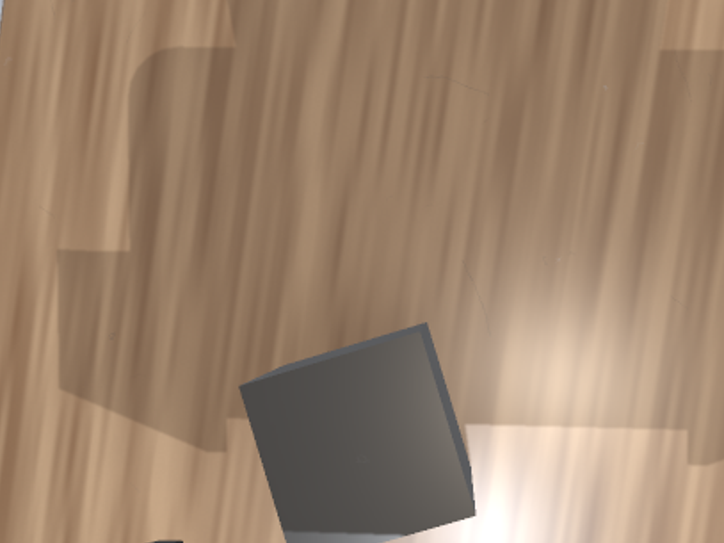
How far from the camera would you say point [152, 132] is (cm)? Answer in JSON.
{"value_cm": 19.5}
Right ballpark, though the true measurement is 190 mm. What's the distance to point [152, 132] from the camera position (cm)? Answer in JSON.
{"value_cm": 19}
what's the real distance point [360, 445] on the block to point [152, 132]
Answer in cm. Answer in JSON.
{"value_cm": 10}
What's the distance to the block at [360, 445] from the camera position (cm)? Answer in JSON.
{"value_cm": 14.3}
